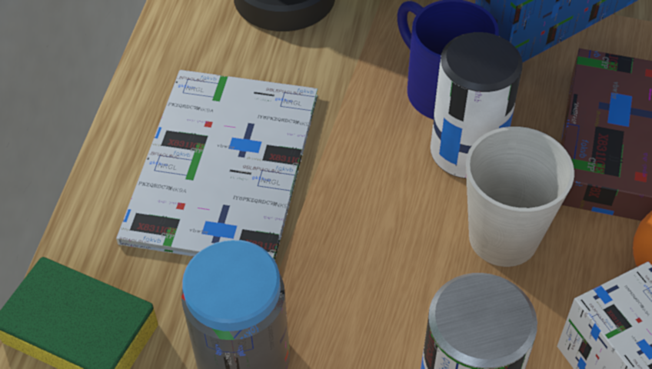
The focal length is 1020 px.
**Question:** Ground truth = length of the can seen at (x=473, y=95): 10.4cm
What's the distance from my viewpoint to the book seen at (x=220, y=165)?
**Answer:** 71.8cm

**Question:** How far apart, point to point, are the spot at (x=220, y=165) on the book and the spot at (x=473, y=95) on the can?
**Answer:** 18.7cm

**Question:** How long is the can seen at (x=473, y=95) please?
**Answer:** 10.4cm

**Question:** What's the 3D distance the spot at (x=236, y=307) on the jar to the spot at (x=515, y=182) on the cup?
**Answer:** 22.8cm

